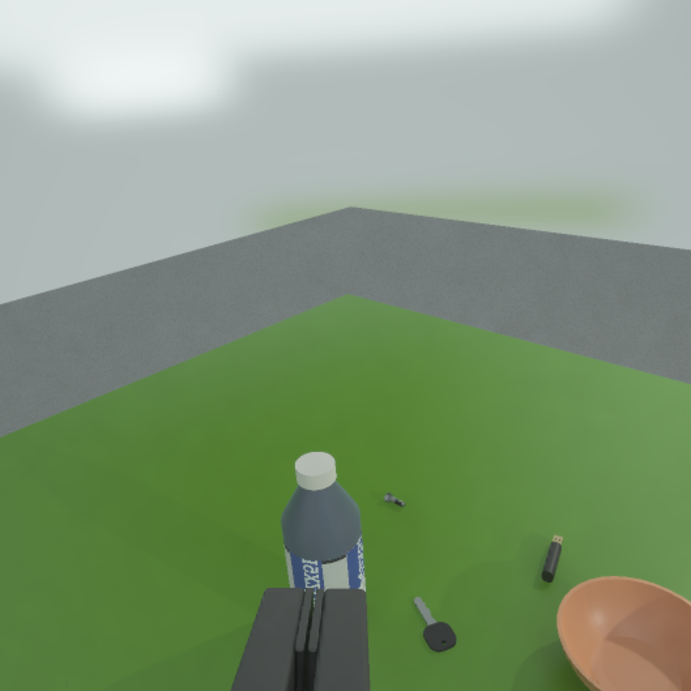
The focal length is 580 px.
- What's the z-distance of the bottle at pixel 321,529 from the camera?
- The distance between the lens and the bottle at pixel 321,529 is 16.9 inches.
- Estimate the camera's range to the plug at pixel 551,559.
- The distance from the camera to the plug at pixel 551,559 is 21 inches.
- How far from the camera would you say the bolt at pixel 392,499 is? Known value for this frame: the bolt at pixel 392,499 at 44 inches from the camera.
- In camera coordinates, the bolt at pixel 392,499 has a depth of 44 inches.
